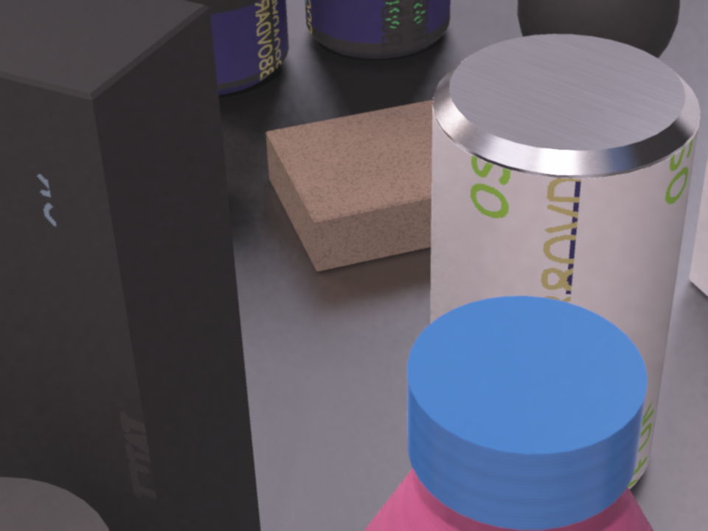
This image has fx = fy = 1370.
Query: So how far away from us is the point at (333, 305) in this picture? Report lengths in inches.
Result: 18.4 in
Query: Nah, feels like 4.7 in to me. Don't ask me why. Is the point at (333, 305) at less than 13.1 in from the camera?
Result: No
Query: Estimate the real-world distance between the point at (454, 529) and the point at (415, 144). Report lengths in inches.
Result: 13.4 in
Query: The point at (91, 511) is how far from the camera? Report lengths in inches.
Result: 10.8 in
